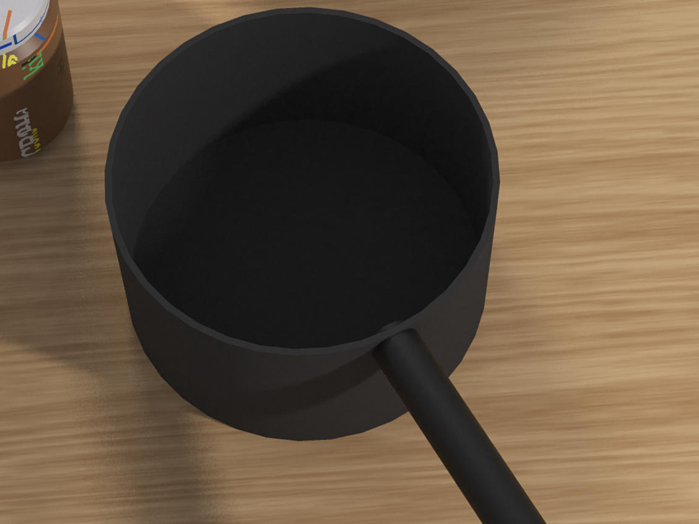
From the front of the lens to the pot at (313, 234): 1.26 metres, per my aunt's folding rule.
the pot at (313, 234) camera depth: 1.26 metres
